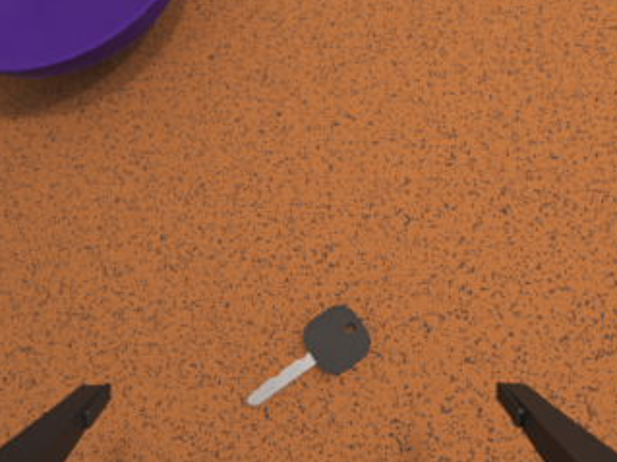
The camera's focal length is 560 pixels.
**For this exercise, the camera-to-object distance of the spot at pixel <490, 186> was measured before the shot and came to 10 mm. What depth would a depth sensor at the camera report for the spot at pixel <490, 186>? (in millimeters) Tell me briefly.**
That 10 mm doesn't fit this picture. I'd estimate 247 mm.

